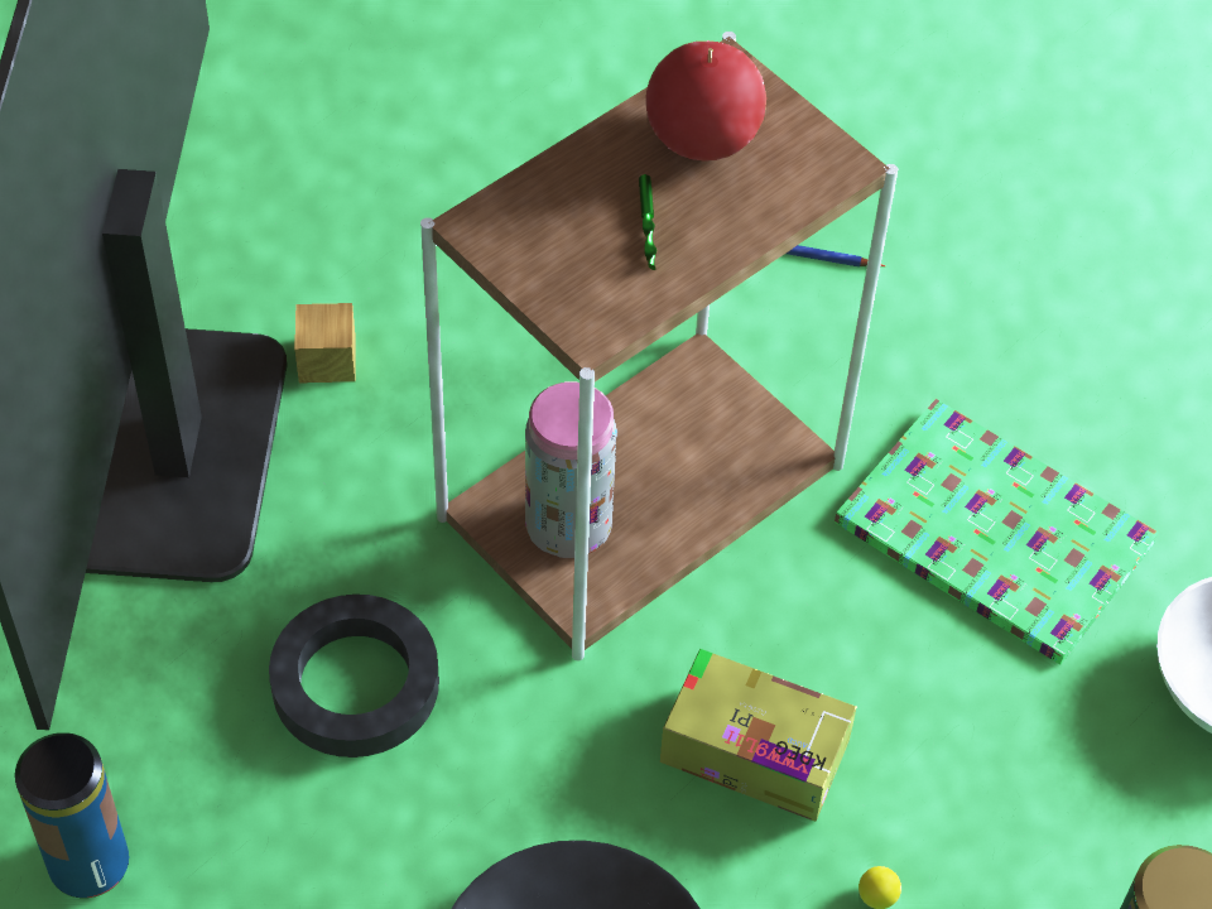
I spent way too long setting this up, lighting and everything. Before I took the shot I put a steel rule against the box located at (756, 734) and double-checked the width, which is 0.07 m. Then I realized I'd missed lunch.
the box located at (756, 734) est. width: 0.07 m
